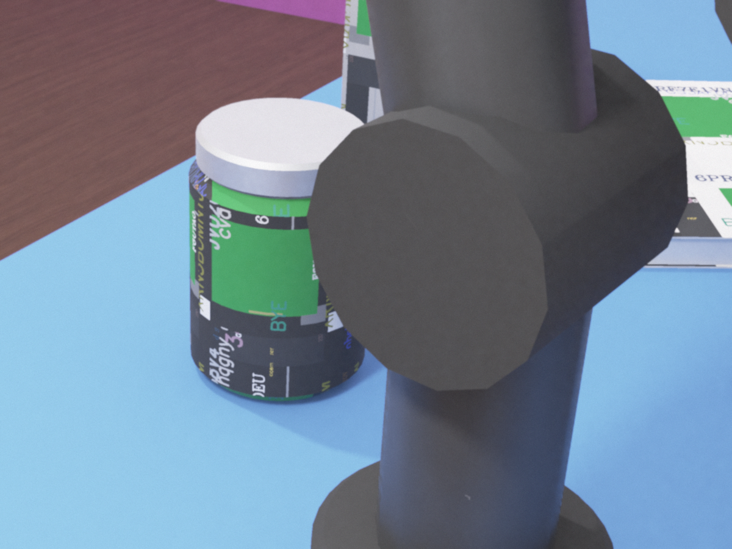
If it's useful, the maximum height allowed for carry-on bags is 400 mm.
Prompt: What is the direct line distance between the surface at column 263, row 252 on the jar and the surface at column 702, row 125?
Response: Roughly 388 mm.

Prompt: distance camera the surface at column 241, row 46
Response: Roughly 3540 mm.

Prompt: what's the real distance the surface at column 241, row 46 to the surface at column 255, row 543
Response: Roughly 3150 mm.

